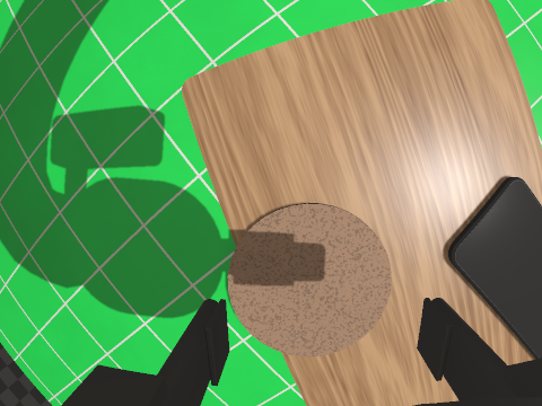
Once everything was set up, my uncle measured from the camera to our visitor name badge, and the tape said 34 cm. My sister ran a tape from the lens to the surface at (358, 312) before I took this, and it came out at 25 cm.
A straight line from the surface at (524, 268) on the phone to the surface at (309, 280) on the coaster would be 18 cm long.
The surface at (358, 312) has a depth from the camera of 25 cm.
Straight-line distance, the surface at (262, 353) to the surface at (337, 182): 15 cm.
